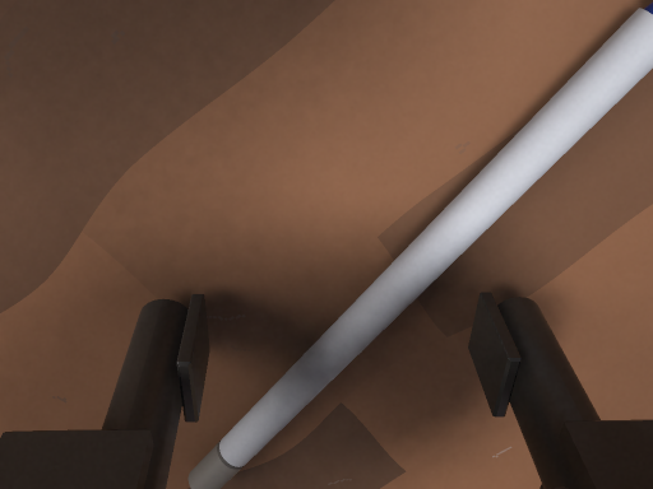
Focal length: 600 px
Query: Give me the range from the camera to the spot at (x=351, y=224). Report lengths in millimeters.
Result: 109
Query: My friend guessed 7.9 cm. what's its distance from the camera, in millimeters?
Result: 109
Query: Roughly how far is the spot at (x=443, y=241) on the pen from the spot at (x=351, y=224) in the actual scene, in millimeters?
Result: 17
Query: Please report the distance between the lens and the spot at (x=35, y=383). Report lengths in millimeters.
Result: 125
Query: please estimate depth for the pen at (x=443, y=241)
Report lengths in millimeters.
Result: 104
